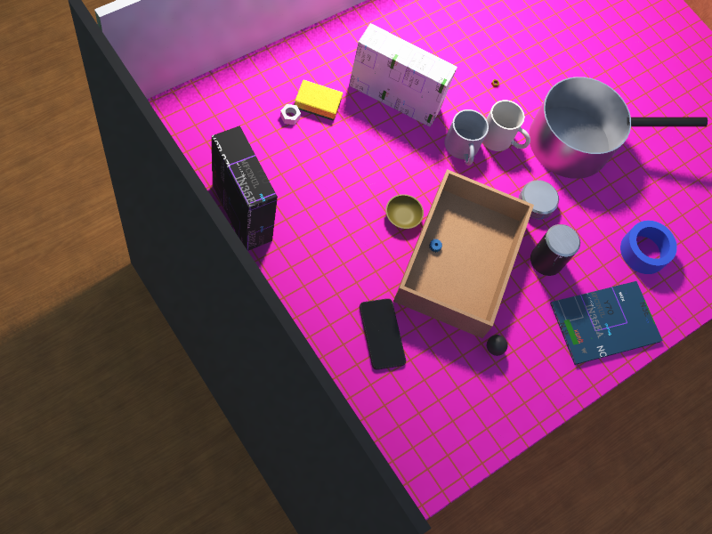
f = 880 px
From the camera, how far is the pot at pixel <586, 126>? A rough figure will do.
2.1 metres.
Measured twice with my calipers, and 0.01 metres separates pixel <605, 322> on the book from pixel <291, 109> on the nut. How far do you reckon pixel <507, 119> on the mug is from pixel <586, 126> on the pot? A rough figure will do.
0.2 metres.
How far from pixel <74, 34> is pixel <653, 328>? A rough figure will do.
2.1 metres.
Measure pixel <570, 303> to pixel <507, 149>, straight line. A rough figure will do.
0.4 metres.
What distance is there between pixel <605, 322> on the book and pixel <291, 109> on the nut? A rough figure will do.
About 0.8 metres, going by the photo. Is 0.01 metres a typo?
